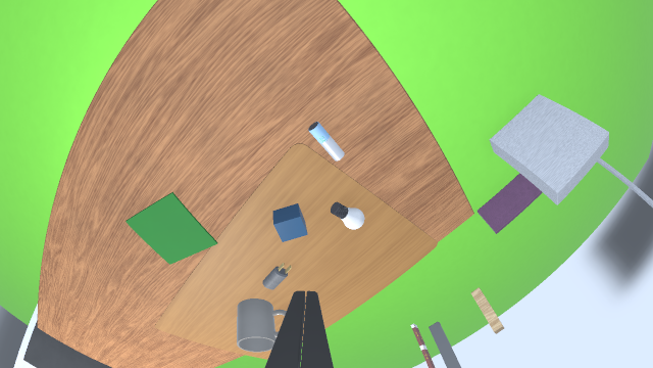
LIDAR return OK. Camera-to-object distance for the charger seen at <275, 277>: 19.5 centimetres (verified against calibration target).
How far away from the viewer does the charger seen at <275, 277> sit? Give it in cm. 19.5
